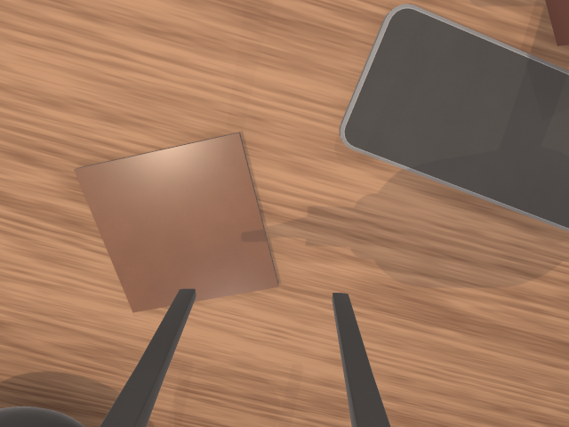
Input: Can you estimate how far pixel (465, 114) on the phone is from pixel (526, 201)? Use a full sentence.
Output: Going straight from pixel (465, 114) on the phone to pixel (526, 201) covers 6 cm.
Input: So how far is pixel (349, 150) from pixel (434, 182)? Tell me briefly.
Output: From pixel (349, 150) to pixel (434, 182) it is 5 cm.
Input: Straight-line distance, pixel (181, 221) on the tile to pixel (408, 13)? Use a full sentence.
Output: A straight line from pixel (181, 221) on the tile to pixel (408, 13) would be 15.7 cm long.
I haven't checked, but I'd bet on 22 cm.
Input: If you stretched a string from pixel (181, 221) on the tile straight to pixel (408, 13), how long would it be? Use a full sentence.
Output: From pixel (181, 221) on the tile to pixel (408, 13) it is 15.7 cm.
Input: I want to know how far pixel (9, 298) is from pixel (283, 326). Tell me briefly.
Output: As the crow flies, pixel (9, 298) to pixel (283, 326) is 17.7 cm.
